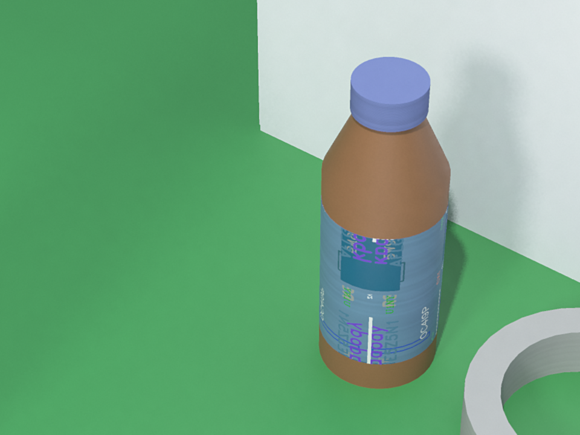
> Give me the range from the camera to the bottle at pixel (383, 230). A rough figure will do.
approximately 24 in
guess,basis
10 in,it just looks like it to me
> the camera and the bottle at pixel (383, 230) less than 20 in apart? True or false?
false
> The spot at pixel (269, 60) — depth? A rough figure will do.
approximately 30 in
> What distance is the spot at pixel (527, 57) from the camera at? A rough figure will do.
approximately 26 in
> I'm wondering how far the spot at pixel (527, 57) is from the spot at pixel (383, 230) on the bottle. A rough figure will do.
approximately 4 in
